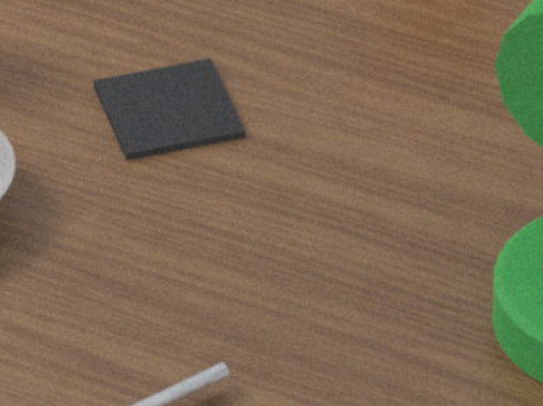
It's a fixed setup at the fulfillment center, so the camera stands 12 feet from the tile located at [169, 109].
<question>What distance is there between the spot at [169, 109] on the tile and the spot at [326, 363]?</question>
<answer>1 foot</answer>
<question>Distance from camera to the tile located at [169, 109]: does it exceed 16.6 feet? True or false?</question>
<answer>false</answer>
